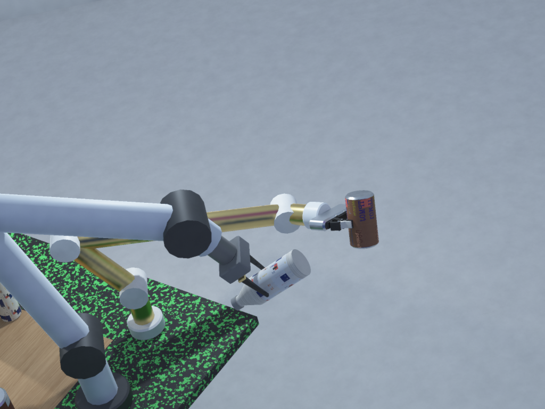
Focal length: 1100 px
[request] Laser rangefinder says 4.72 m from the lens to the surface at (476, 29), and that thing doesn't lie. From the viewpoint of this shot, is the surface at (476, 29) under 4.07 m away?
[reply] no
